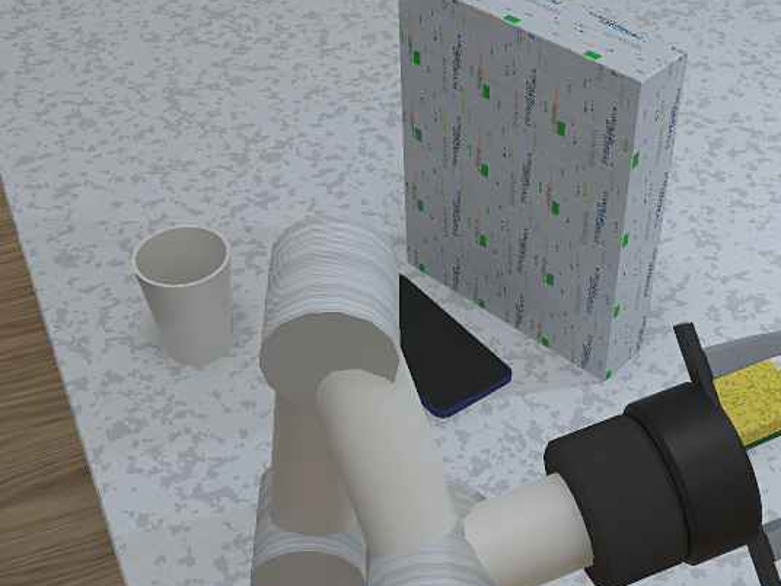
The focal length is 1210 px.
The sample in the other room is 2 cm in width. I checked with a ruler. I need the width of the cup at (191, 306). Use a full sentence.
Measured across, the cup at (191, 306) comes to 6 cm.
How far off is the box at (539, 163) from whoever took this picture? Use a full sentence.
The range from the camera to the box at (539, 163) is 88 cm.
